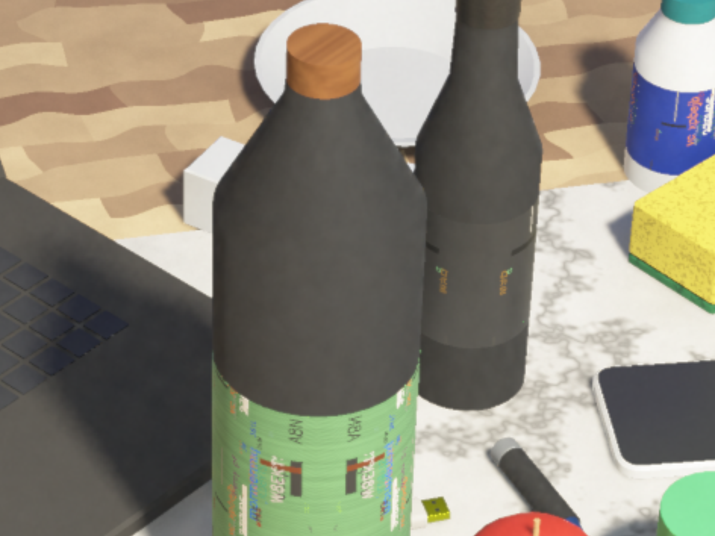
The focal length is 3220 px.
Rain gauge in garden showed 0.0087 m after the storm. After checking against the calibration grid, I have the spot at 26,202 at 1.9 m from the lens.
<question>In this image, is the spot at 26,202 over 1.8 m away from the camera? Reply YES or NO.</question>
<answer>YES.</answer>
